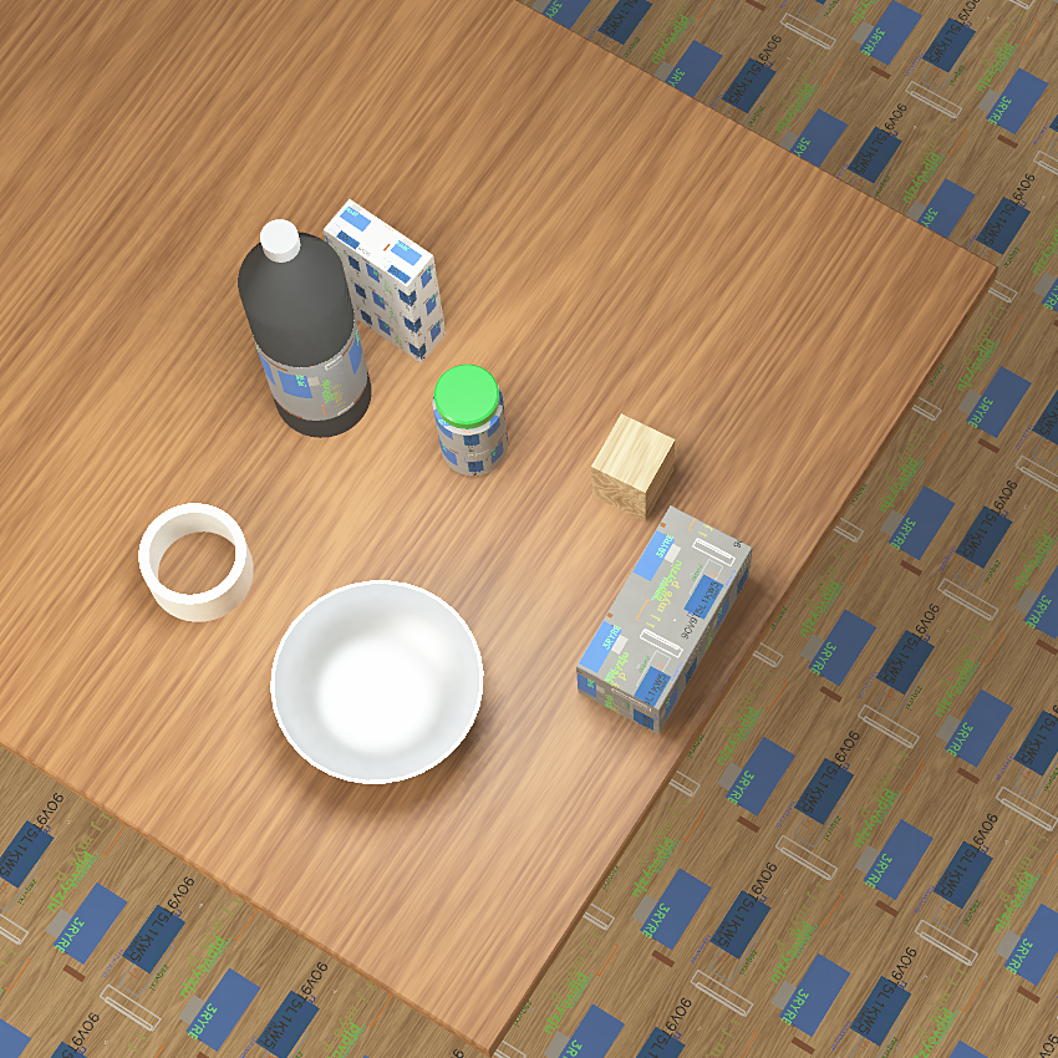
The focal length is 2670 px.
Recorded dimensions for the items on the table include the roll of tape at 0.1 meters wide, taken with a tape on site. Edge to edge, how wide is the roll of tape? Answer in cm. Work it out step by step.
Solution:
Physical size = 10.0 cm, as given
There's nothing to calculate: the width is 10.0 cm.
